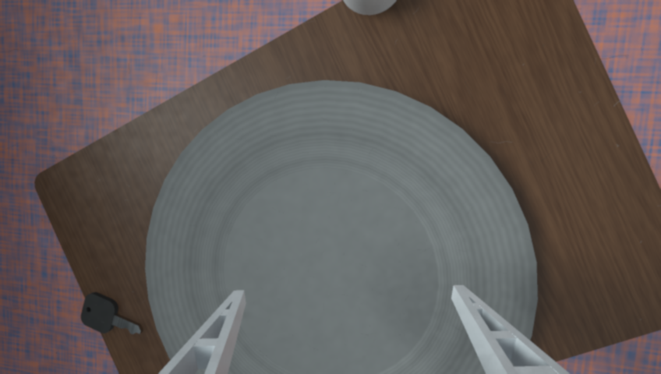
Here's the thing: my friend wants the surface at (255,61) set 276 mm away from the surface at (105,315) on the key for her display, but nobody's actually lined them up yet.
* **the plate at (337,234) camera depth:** 220 mm
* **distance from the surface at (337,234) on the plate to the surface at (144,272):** 149 mm
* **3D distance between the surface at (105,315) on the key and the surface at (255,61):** 217 mm
